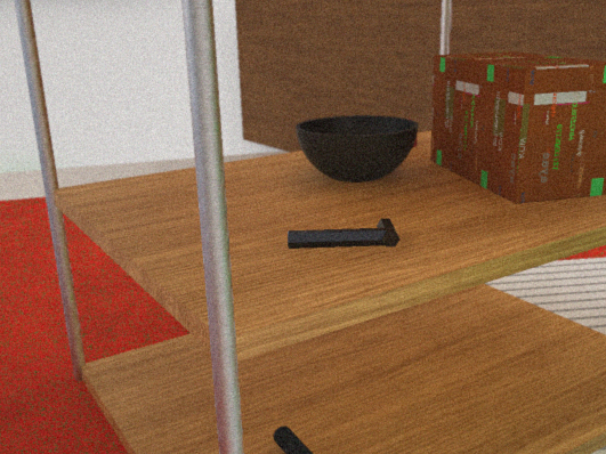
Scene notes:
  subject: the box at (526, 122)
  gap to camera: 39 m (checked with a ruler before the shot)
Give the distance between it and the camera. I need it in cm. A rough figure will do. About 39 cm, going by the photo. Is 39 m a typo?
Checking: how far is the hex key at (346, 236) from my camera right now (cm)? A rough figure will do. Approx. 34 cm.
